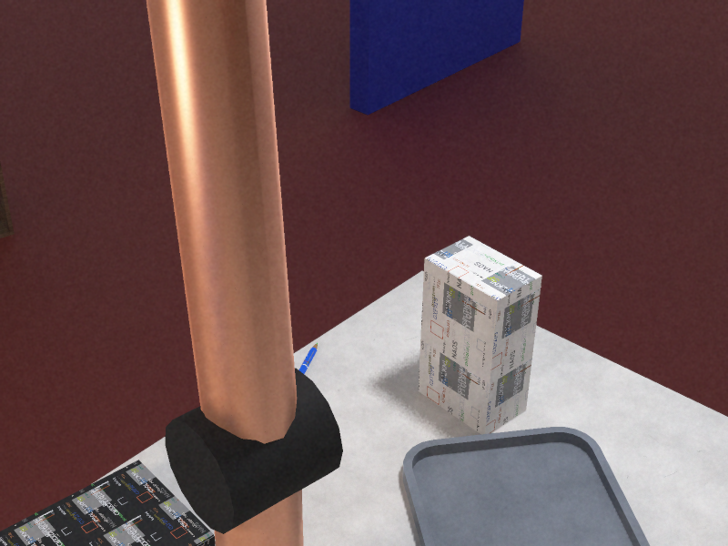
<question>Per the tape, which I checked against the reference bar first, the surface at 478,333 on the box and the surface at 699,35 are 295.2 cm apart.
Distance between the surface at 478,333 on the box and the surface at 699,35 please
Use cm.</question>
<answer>295.2 centimetres</answer>
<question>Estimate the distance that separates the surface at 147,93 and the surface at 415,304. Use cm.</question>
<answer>221.3 centimetres</answer>
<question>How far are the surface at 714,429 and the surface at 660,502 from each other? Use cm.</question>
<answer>Straight line: 11.3 centimetres.</answer>
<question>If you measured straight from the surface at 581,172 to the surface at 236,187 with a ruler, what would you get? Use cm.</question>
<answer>It comes to 232.3 centimetres.</answer>
